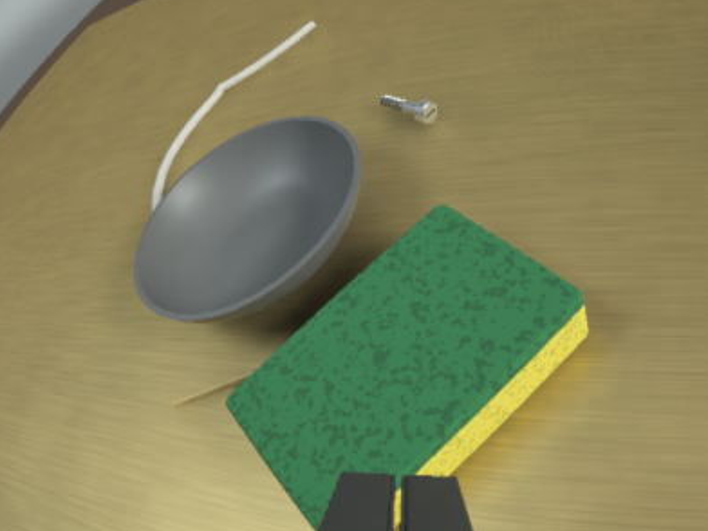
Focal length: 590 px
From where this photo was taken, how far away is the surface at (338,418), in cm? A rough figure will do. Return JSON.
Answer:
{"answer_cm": 18}
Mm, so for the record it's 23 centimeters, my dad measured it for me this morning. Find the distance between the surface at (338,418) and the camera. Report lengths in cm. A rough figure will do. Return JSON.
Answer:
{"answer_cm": 23}
